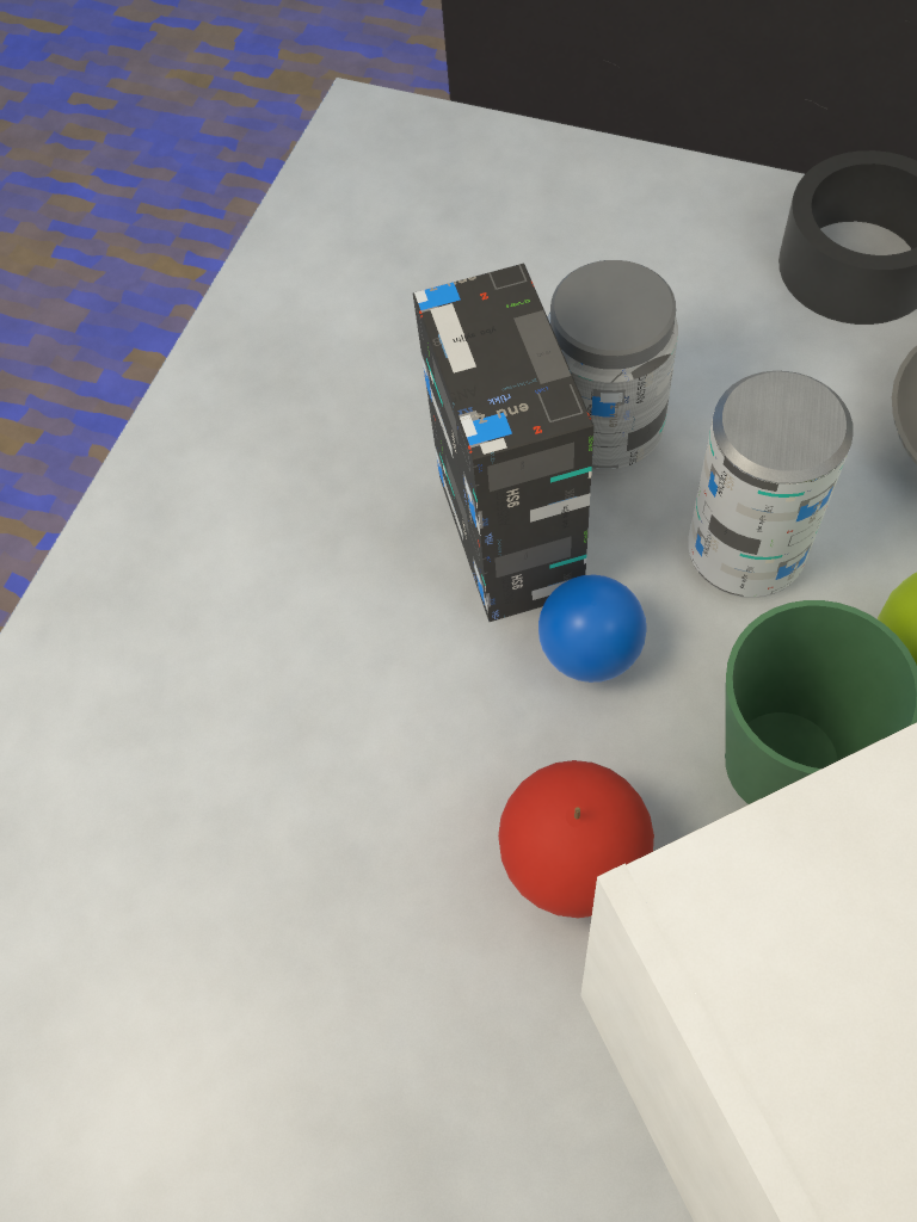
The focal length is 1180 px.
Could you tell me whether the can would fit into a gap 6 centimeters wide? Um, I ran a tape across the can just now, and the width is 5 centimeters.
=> Yes.
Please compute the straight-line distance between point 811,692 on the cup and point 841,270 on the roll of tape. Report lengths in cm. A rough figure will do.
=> About 21 centimeters.
